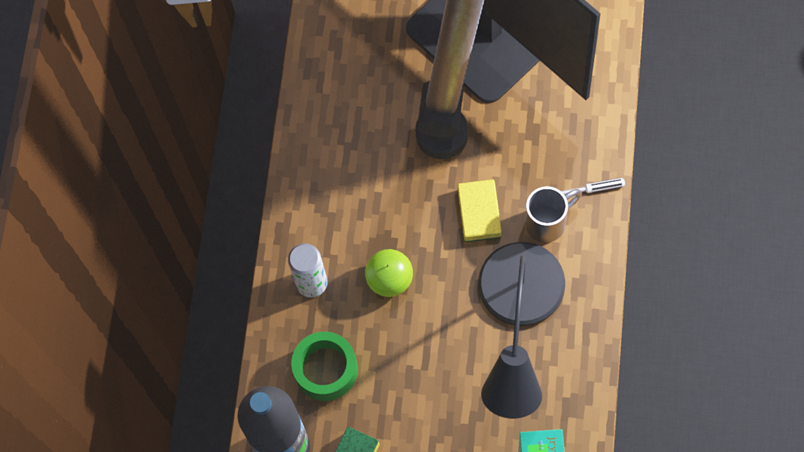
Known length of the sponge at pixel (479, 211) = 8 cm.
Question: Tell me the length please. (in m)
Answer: 0.08 metres

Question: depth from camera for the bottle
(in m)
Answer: 2.02 metres

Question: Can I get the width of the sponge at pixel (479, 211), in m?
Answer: 0.05 metres

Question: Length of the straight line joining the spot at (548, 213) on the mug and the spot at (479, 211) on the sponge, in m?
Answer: 0.09 metres

